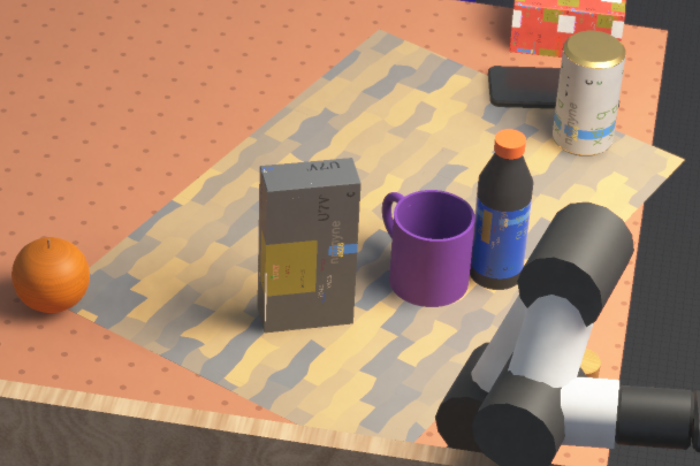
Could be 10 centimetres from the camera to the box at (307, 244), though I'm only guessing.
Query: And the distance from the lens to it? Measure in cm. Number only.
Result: 221
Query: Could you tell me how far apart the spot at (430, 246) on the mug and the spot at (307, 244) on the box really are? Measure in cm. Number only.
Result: 13
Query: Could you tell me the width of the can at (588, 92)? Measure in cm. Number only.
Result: 6
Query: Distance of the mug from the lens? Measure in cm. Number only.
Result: 227
